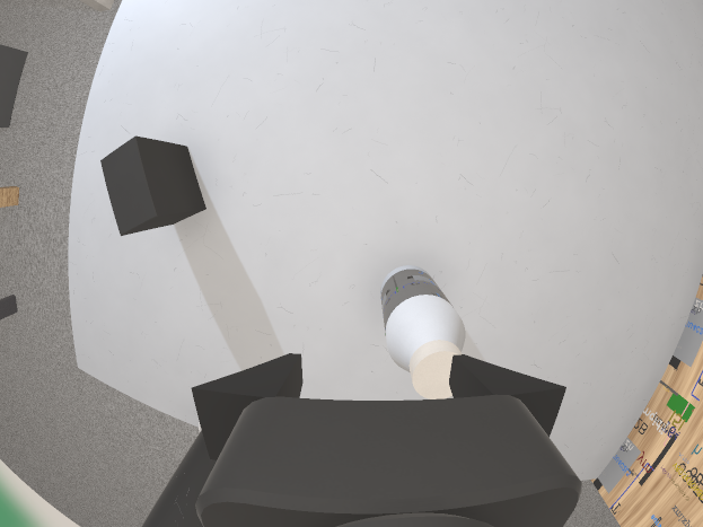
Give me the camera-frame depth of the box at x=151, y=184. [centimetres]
20.7
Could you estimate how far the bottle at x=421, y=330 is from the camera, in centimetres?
17.6
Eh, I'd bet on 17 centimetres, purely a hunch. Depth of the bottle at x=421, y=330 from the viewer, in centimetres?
17.6
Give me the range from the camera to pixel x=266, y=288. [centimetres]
30.1
